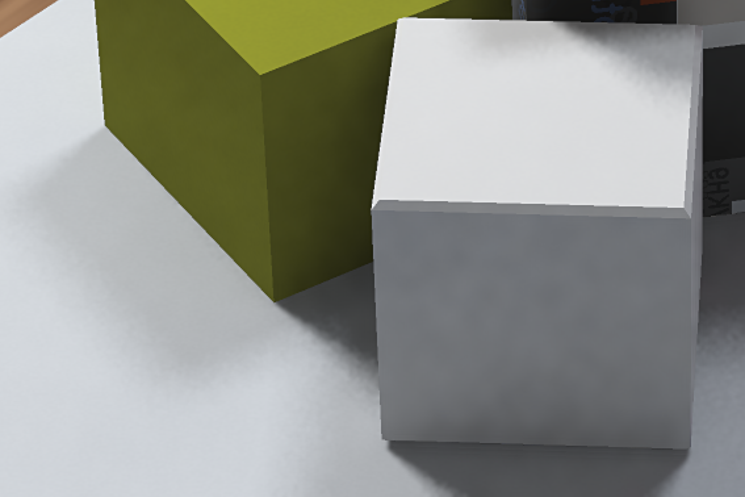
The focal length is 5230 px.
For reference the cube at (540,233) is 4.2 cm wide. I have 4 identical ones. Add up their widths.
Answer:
That would be 16.8 cm.
